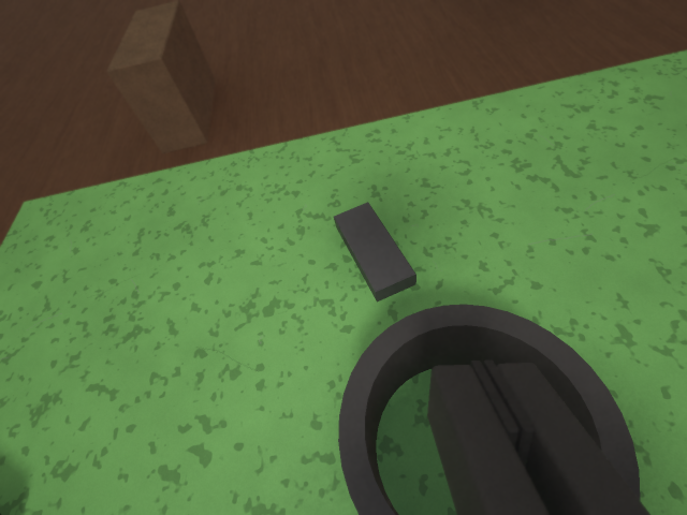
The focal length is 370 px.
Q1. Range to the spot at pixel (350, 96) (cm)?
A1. ~156.6 cm

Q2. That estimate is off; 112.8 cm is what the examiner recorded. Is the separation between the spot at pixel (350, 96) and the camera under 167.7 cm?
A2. yes

